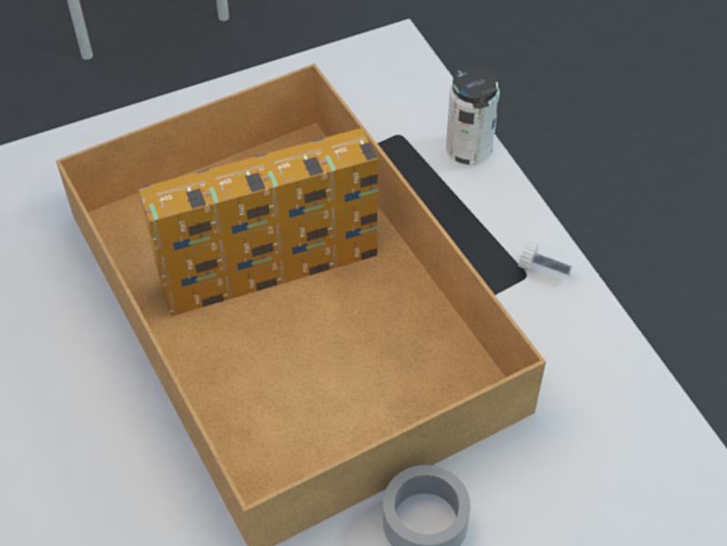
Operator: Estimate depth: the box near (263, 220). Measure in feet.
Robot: 4.9 feet
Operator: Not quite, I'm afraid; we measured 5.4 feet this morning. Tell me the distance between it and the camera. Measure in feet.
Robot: 5.4 feet
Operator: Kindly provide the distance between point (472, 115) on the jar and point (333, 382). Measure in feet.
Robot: 1.6 feet
